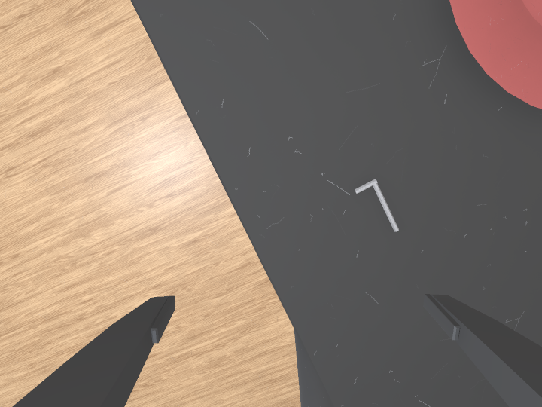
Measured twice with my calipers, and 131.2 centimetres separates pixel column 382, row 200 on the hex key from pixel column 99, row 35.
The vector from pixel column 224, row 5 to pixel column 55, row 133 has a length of 131.2 centimetres.
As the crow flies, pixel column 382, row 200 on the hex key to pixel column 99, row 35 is 131.2 centimetres.
